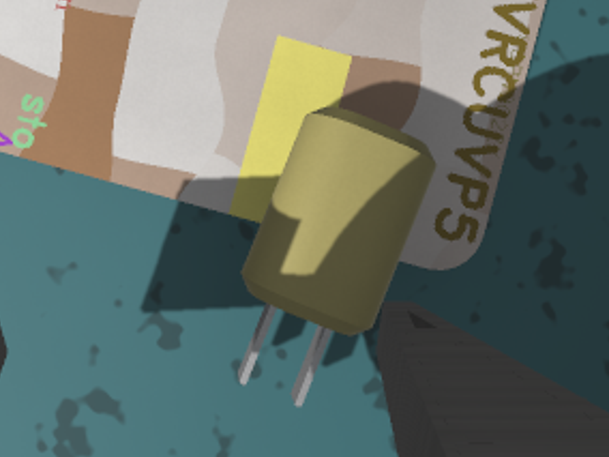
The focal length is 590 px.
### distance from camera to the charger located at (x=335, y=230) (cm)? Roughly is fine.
Looks like 12 cm.

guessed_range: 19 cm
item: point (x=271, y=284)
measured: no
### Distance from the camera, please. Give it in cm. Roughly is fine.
Roughly 12 cm.

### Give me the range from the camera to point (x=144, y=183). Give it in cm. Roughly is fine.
It's about 13 cm away.

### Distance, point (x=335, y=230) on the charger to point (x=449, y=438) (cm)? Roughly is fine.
Estimated: 5 cm.

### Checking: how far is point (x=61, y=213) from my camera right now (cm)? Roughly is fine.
13 cm from the camera.

